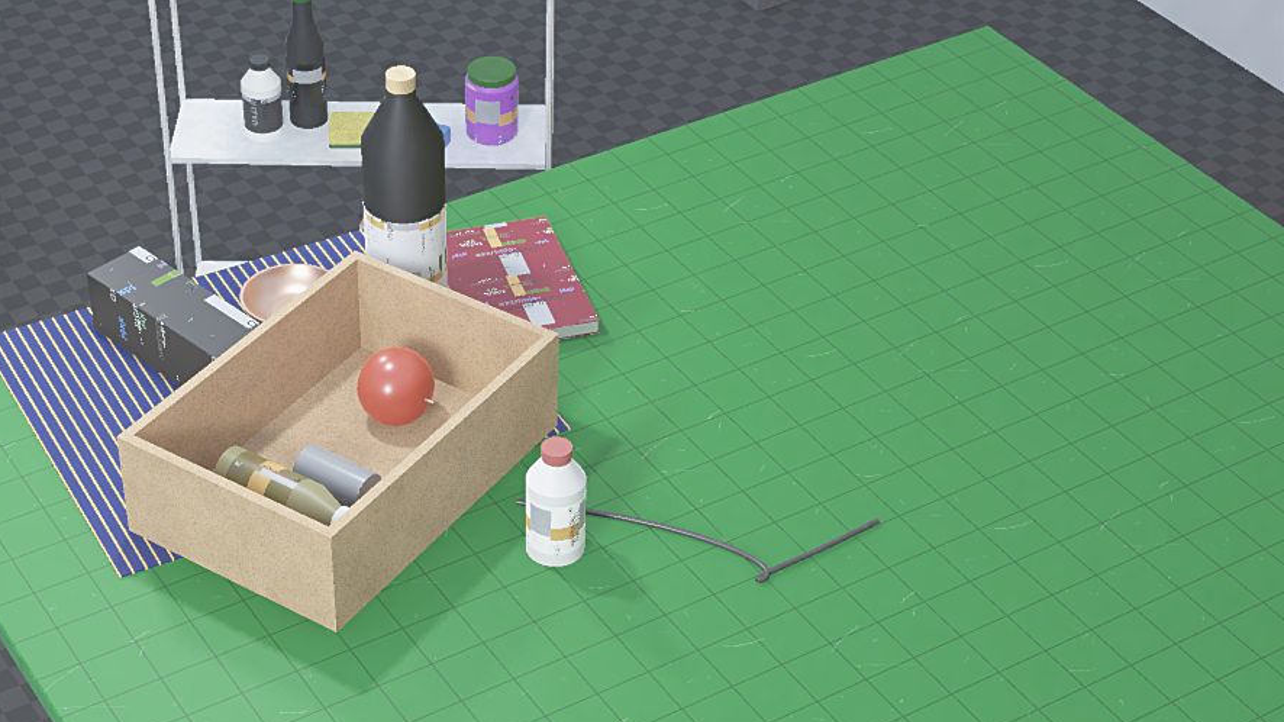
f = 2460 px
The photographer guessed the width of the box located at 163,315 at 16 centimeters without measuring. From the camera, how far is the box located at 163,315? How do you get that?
Real size ≈ 10.2 cm
Edges: (135, 356), (187, 277)
Size in pixels = sqrt((187 - 135)^2 + (356 - 277)^2) = 95 px
Distance from the camera = focal length * real size / size in pixels = 2460 * 10.2 / 95 = 264.1 cm
